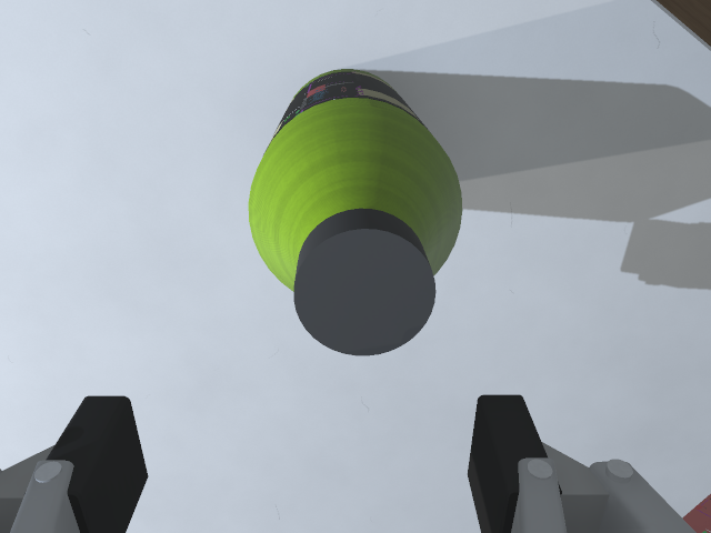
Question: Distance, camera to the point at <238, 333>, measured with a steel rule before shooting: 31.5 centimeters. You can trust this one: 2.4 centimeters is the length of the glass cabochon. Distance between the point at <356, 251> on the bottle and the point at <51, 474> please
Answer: It comes to 7 centimeters.

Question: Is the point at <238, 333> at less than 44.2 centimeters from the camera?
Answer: Yes

